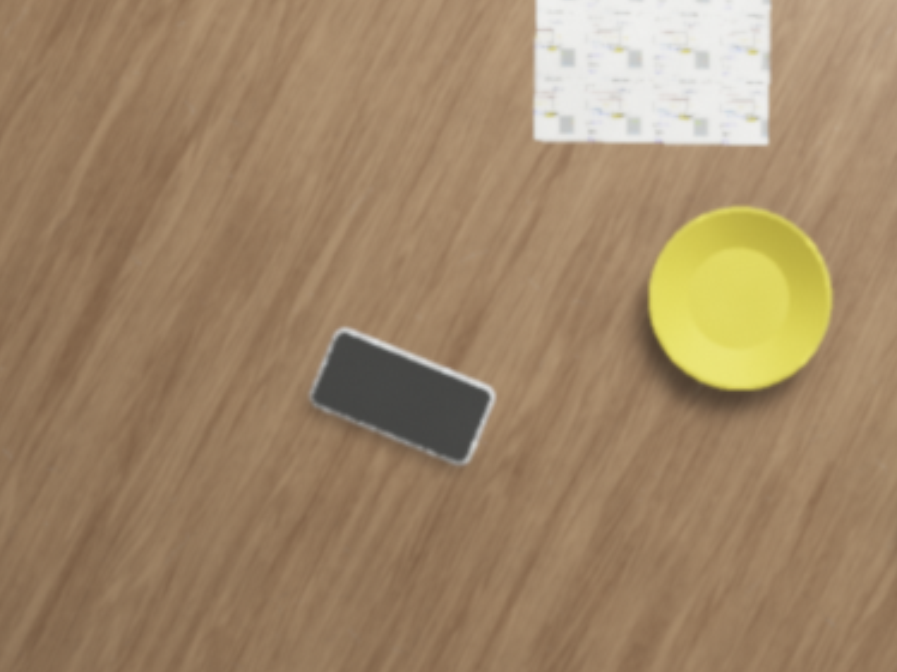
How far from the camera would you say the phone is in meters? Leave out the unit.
1.6
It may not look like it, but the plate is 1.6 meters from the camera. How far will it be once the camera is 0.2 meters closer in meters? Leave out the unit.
1.4
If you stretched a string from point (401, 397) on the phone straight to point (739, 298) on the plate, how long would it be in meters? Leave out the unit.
0.3
